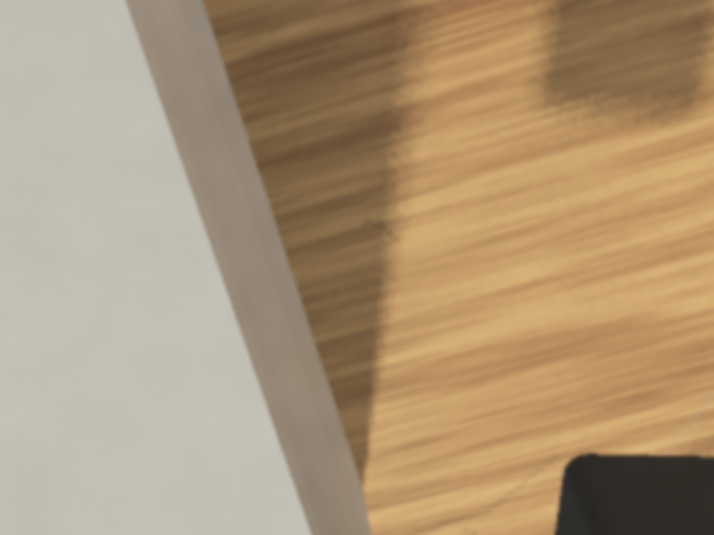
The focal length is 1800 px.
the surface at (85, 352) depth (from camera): 10 centimetres
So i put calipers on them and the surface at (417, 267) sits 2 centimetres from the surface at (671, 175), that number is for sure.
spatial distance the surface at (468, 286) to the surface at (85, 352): 5 centimetres
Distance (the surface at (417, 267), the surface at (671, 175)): 2 centimetres
